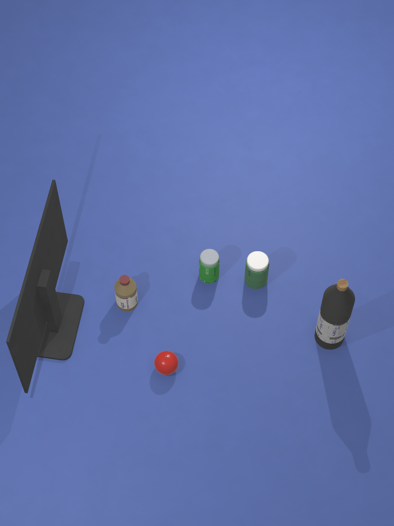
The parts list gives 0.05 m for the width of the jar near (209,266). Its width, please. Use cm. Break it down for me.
True span = 5.0 cm (your figure)
So the width is 5.0 cm.
